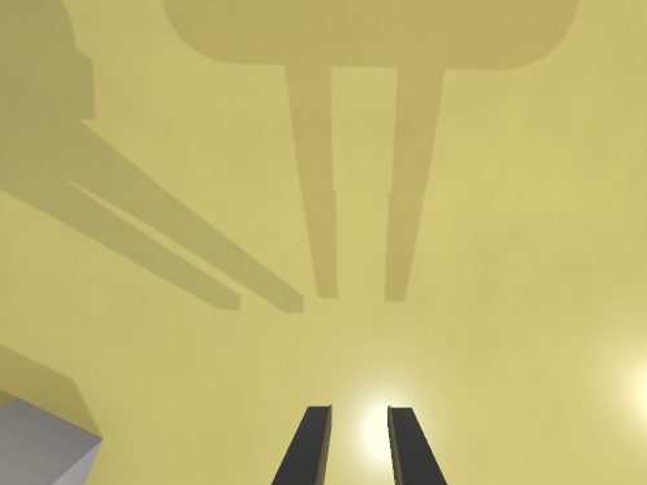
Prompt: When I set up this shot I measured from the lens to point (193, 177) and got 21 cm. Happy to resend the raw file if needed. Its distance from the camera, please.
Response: Depth: 21 cm.

